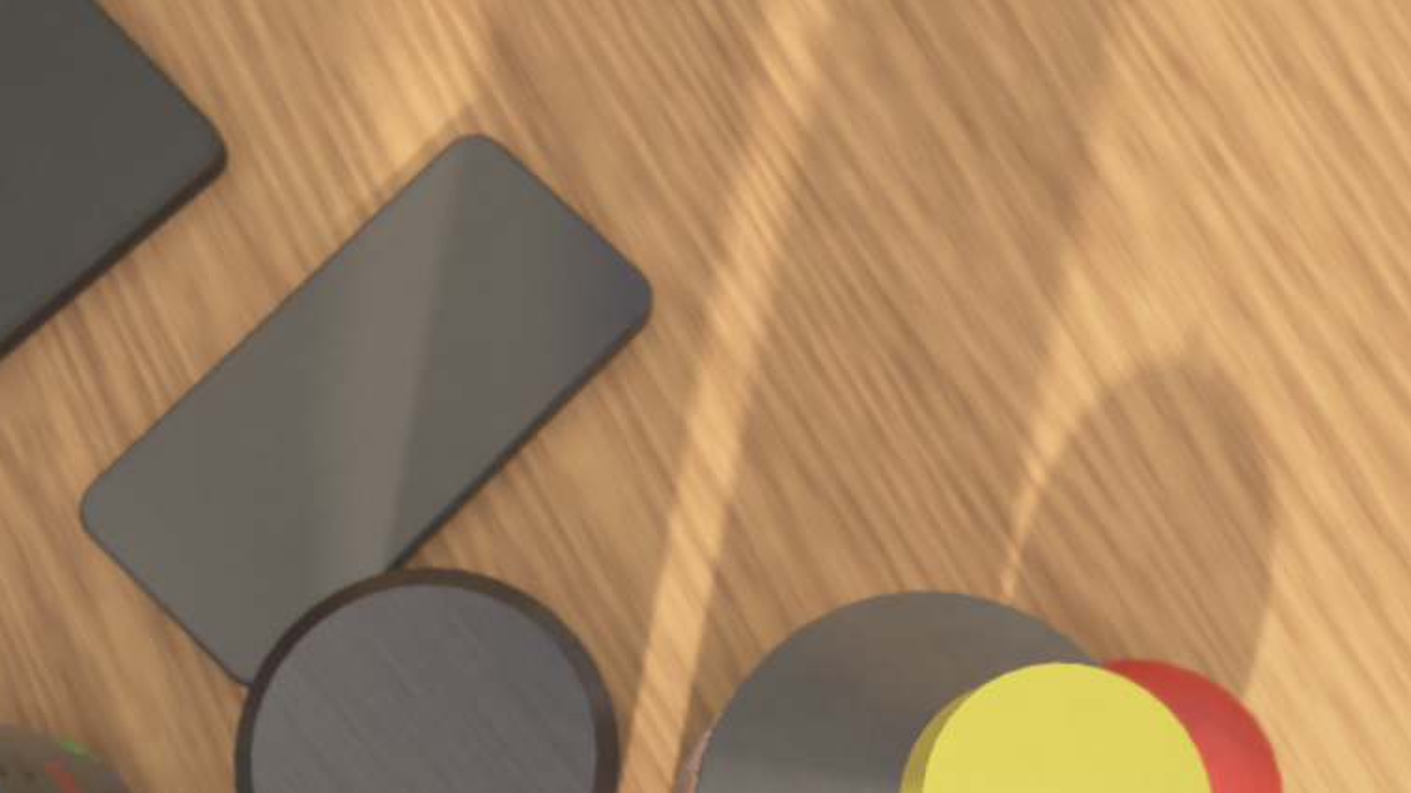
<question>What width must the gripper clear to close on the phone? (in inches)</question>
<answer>2.8</answer>
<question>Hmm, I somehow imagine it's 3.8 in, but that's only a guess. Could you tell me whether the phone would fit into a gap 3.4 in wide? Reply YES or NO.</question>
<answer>YES</answer>
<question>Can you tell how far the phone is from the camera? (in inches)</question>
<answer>15.1</answer>
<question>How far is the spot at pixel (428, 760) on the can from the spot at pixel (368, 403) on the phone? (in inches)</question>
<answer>6</answer>
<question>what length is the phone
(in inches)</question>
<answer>5.7</answer>
